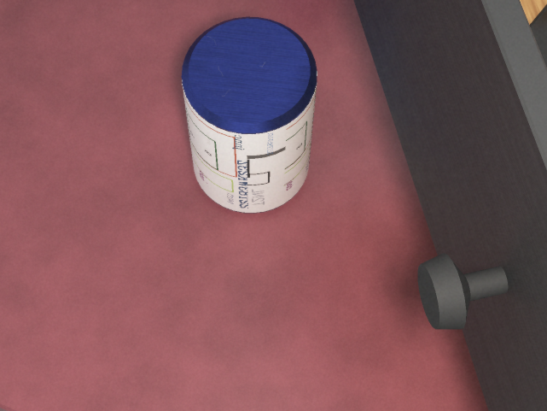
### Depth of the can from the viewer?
53.3 centimetres

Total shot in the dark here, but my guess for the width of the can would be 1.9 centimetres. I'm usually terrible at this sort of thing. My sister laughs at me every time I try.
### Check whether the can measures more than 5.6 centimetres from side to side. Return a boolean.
true

